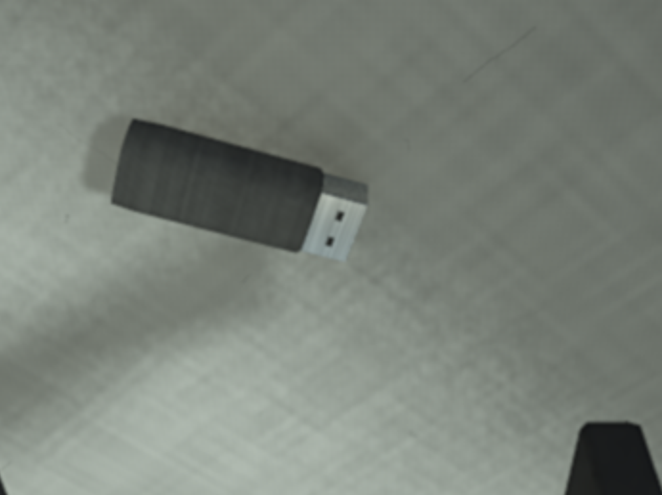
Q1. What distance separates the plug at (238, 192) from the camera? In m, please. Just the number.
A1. 0.175

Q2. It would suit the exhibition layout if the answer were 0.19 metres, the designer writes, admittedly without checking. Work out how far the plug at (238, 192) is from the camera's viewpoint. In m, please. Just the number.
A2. 0.175

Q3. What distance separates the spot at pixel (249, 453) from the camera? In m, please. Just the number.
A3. 0.248

